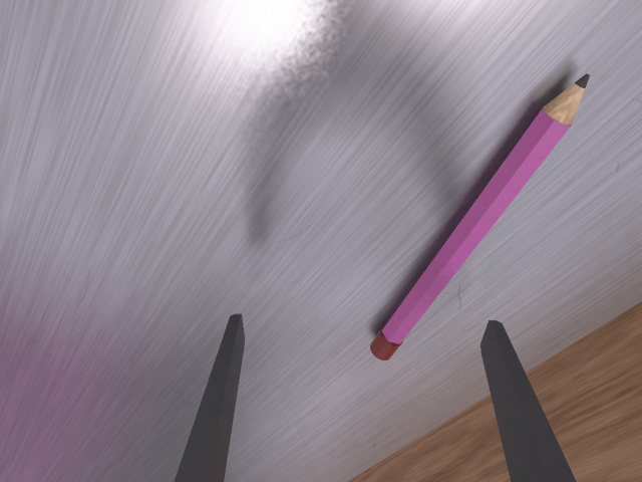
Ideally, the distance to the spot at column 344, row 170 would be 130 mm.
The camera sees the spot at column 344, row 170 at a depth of 114 mm.
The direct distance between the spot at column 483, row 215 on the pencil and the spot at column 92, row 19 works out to 89 mm.
